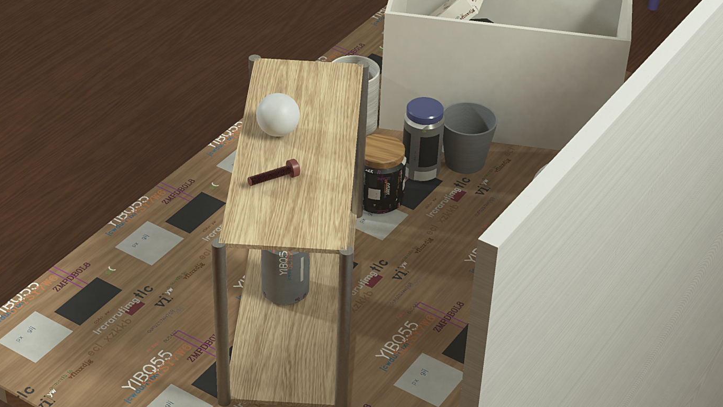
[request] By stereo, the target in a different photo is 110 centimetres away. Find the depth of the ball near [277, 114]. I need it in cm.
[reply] 186 centimetres
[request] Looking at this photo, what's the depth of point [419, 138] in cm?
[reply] 223 centimetres
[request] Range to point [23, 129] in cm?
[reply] 352 centimetres
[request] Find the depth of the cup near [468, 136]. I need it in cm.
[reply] 224 centimetres
